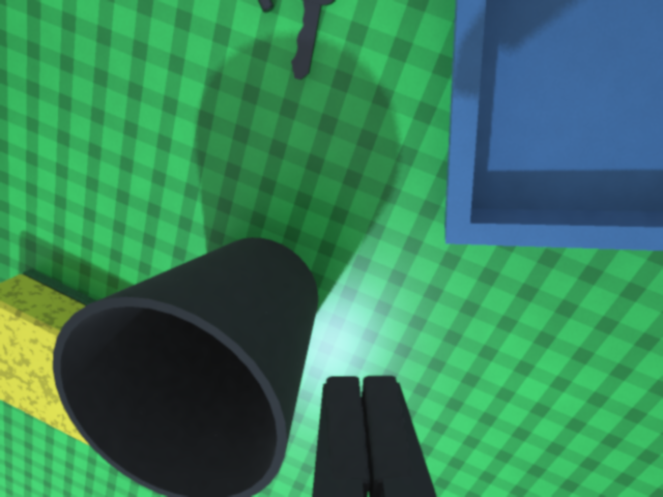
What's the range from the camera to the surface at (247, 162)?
About 180 mm
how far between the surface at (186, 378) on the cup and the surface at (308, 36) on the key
About 147 mm
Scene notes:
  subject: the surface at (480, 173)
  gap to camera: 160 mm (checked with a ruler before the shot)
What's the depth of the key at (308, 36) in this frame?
About 157 mm
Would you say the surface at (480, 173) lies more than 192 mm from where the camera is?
No
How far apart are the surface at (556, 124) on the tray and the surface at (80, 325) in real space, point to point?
About 174 mm
